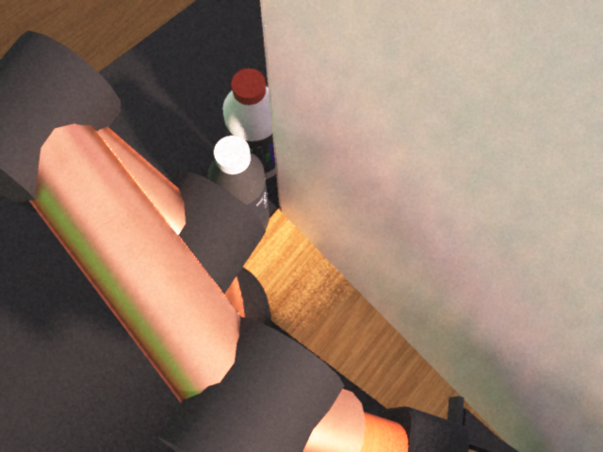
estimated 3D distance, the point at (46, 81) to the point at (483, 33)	31 centimeters.
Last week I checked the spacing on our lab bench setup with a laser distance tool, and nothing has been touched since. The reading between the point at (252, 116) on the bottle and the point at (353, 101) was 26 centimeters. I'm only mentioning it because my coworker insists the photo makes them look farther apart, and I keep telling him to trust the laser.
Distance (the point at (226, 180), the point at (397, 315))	20 centimeters.
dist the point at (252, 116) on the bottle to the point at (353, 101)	26 centimeters.
